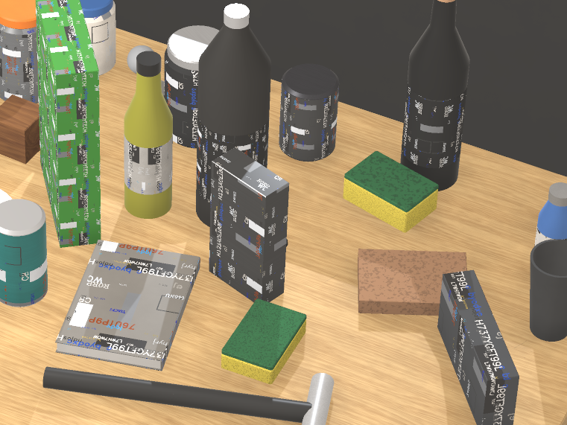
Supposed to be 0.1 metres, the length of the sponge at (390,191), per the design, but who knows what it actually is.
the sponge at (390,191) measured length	0.11 metres
